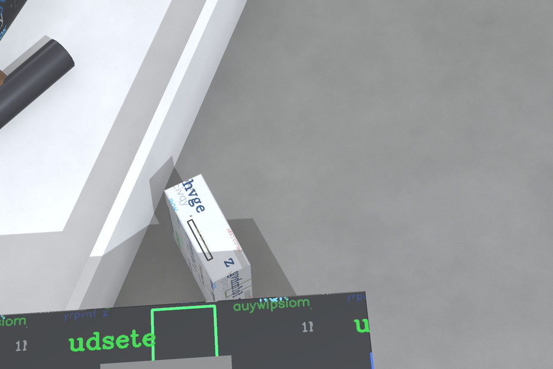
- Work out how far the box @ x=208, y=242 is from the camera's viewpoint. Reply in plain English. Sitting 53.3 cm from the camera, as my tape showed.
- The box @ x=208, y=242 is at a depth of 53.3 cm.
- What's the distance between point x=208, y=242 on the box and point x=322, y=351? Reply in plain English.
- A straight line from point x=208, y=242 on the box to point x=322, y=351 would be 11.7 cm long.
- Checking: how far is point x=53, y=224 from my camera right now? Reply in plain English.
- The camera sees point x=53, y=224 at a depth of 60.2 cm.
